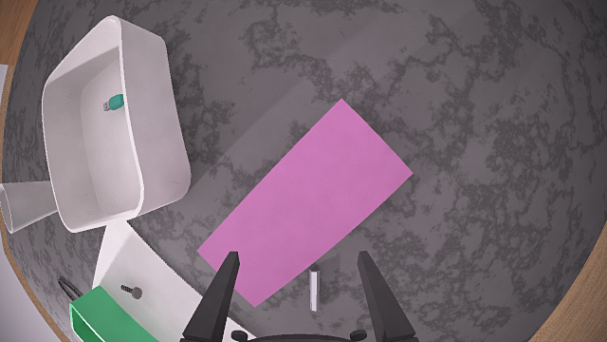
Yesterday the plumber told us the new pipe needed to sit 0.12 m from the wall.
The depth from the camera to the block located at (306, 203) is 0.138 m.
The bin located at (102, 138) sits 0.211 m from the camera.
